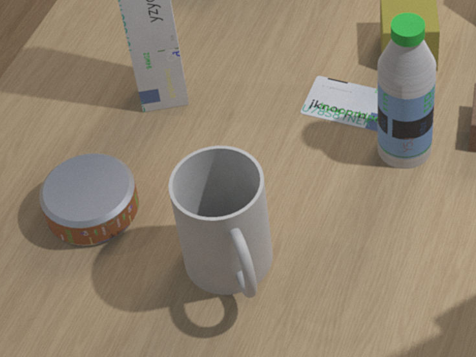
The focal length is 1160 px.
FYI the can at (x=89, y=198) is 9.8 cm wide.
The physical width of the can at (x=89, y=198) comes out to 9.8 cm.
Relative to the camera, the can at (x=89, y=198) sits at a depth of 121.9 cm.
